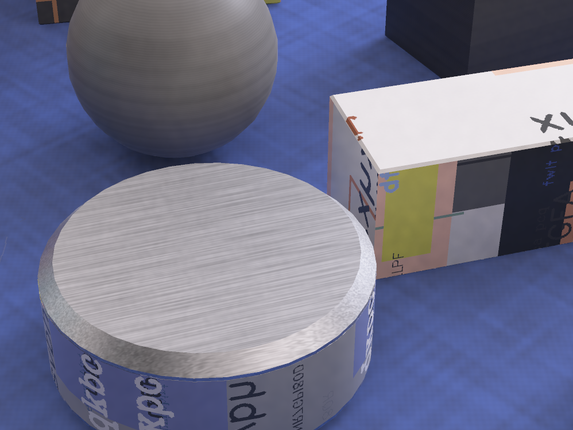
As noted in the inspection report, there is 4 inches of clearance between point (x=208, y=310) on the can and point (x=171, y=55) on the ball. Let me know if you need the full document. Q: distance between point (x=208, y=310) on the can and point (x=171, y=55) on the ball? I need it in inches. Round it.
4 inches

